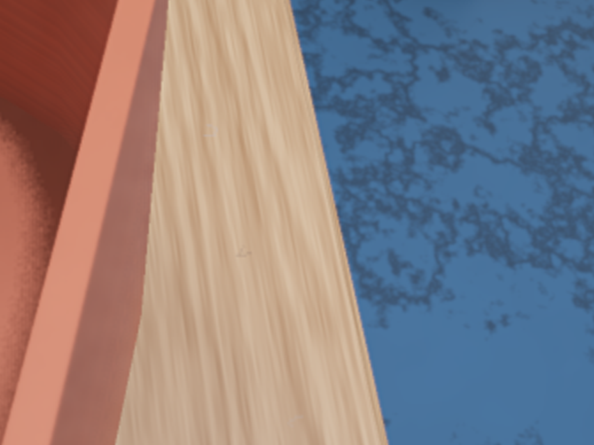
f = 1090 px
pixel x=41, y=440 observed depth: 8.3 cm
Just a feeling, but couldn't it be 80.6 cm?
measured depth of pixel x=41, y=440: 8.3 cm
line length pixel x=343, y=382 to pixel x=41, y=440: 11 cm
